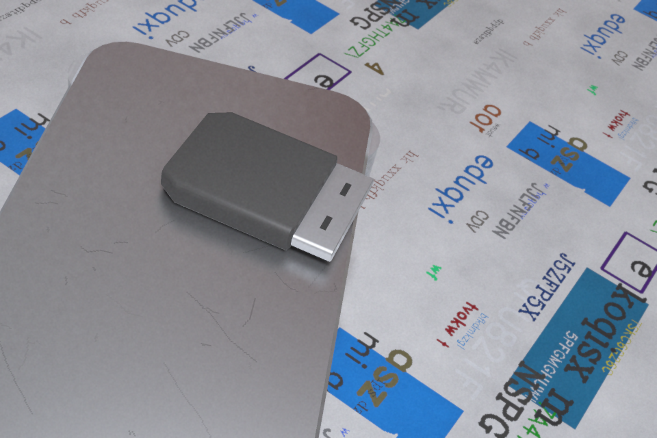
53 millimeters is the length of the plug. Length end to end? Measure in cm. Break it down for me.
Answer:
Physical span = 5.3 cm (from the question)
No estimate is needed, so the answer is 5.3 cm.
